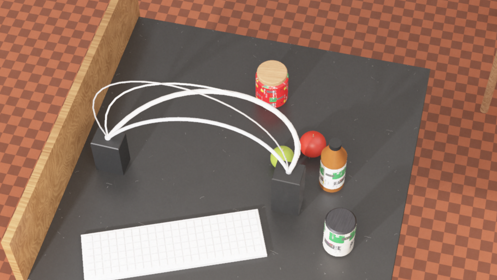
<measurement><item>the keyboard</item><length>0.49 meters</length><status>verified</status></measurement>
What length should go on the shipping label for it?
0.49 meters
